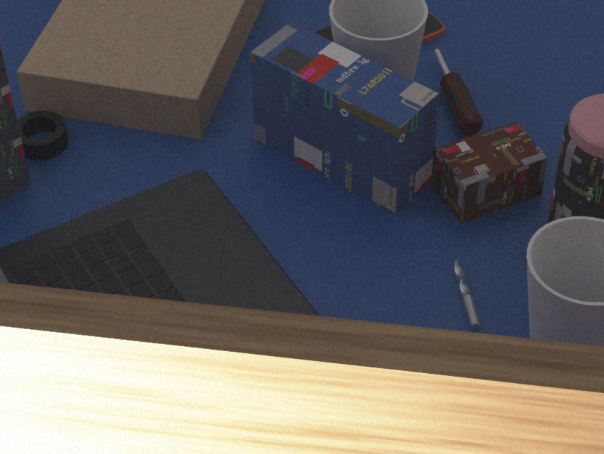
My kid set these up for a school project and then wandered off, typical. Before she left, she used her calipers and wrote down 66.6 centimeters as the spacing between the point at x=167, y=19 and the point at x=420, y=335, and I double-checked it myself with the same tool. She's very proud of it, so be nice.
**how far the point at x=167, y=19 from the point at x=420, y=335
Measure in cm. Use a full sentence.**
The segment joining the point at x=167, y=19 and the point at x=420, y=335 has a length of 66.6 centimeters.

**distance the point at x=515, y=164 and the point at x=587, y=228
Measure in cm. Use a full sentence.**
Measured in 3D, the distance from the point at x=515, y=164 to the point at x=587, y=228 is 10.1 centimeters.

